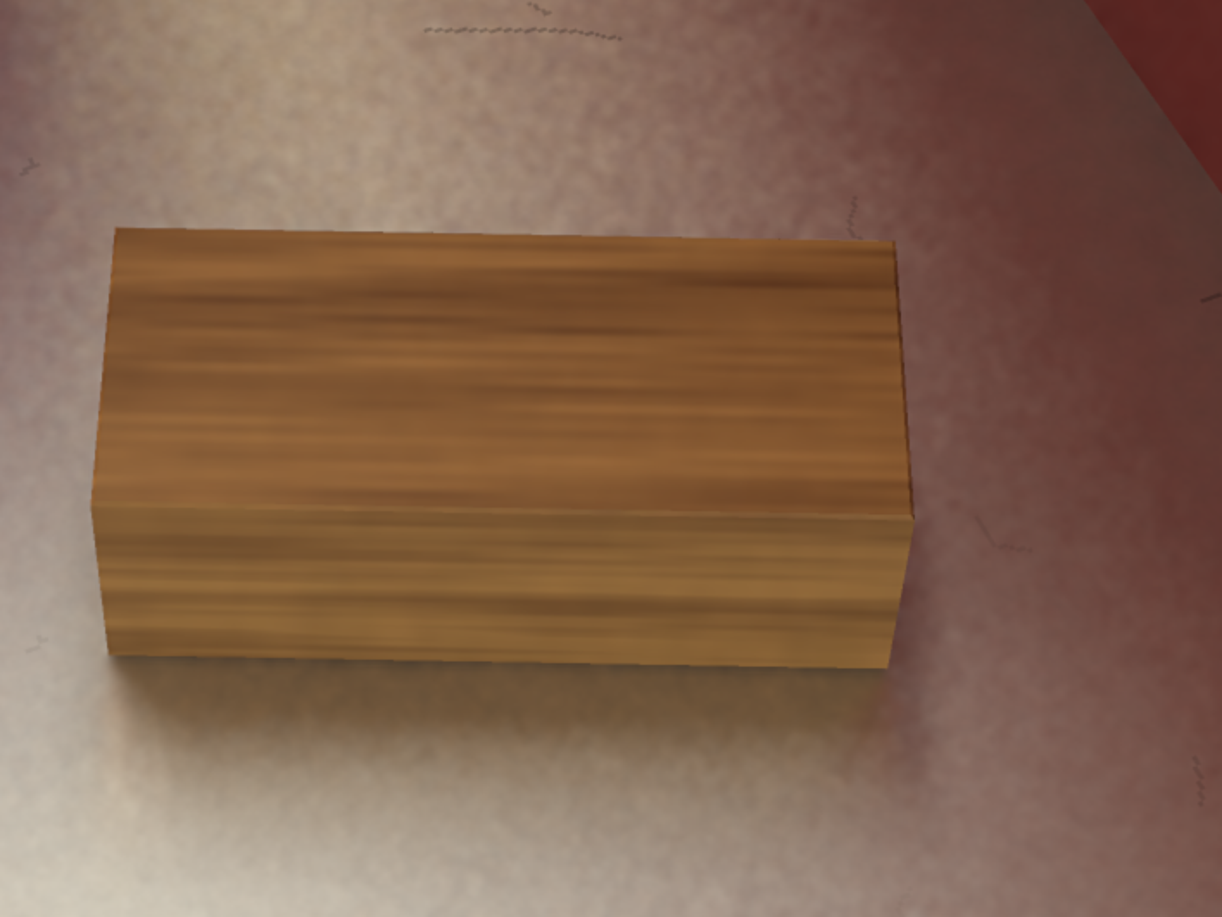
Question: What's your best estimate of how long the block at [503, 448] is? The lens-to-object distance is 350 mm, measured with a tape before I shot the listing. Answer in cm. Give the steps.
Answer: Distance from the camera = 35.0 cm (given)
Endpoints: (96, 440), (908, 455)
Size in the image = √((908 - 96)² + (455 - 440)²) = 812 px
Focal length ≈ 3860 px
Real size = distance from the camera × size in the image / focal length = 35.0 × 812 / 3860 = 7.4 cm
